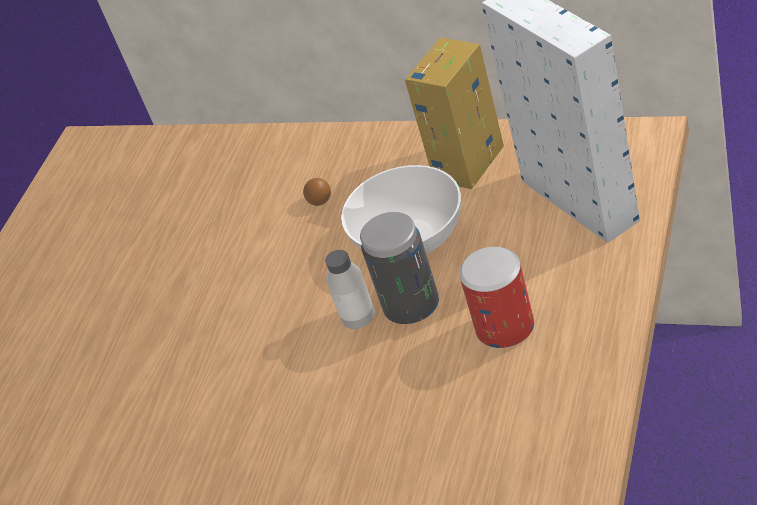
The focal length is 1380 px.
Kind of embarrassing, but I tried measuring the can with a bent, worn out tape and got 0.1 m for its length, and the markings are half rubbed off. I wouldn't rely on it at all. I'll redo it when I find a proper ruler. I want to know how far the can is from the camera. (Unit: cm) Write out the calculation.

Actual size ≈ 12.6 cm
Edge pixels: (484, 248), (509, 346)
Size in pixels = sqrt((509 - 484)^2 + (346 - 248)^2) = 101 px
Distance = focal length * actual size / size in pixels = 1380 * 12.6 / 101 = 172.2 cm
